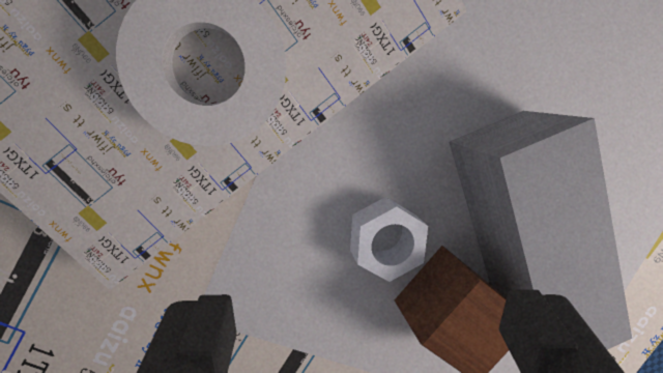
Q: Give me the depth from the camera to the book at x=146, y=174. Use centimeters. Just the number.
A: 18.5
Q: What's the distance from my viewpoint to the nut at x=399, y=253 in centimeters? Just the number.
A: 23.5
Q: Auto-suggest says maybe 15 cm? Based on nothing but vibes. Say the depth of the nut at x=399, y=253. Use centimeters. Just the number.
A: 23.5
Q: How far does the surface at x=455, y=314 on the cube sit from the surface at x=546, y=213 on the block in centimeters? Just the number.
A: 6.8
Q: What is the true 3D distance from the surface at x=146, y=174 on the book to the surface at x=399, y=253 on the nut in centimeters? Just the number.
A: 14.2
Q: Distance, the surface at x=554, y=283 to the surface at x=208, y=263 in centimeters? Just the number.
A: 18.6
